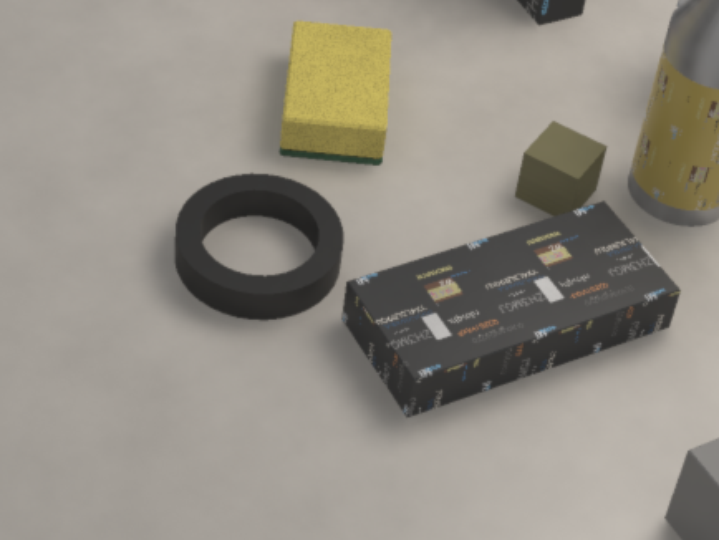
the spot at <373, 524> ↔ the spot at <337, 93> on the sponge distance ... 329 mm.
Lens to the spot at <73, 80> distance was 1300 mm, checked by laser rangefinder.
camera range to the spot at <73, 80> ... 1300 mm.
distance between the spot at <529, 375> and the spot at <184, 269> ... 227 mm.
